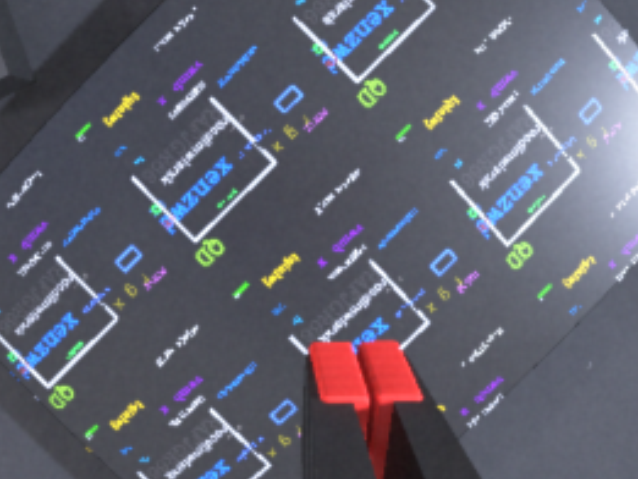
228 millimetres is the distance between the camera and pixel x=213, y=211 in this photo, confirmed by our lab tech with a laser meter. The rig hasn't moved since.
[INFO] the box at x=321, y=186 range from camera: 230 millimetres
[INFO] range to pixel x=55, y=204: 224 millimetres
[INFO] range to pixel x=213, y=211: 228 millimetres
